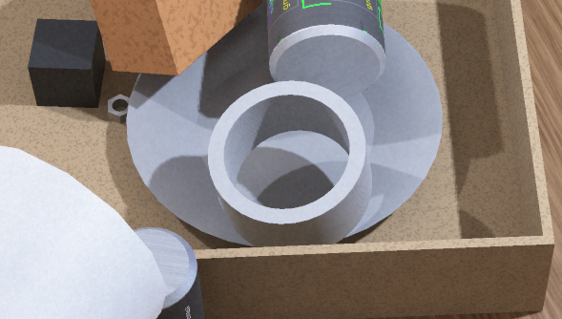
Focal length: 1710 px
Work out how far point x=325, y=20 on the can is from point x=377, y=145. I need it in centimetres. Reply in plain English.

My estimate is 9.8 centimeters.

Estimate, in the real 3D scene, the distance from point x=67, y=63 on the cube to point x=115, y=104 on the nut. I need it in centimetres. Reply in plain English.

They're about 4.6 centimeters apart.

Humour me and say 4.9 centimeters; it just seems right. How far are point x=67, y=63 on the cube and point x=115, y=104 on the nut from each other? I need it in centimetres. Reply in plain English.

4.6 centimeters

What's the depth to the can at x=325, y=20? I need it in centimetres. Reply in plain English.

105.7 centimeters, roughly.

